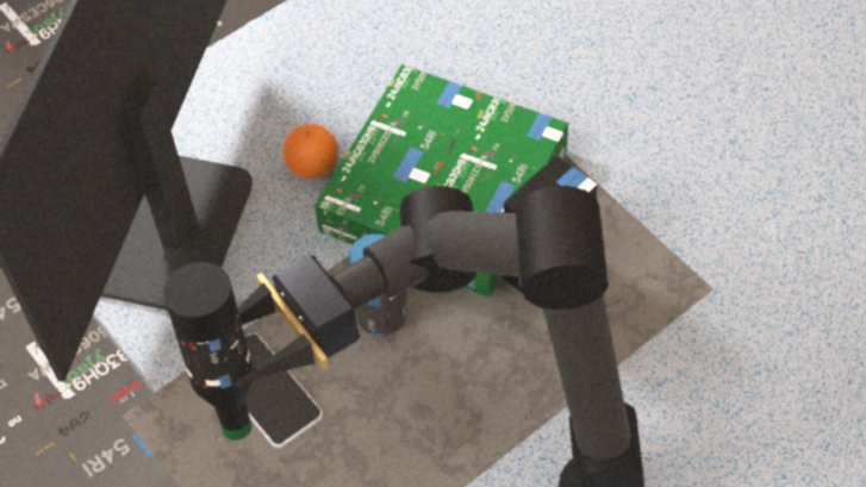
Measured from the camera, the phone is 1.89 m away.
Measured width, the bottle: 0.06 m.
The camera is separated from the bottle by 1.5 m.
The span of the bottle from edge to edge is 0.06 m.
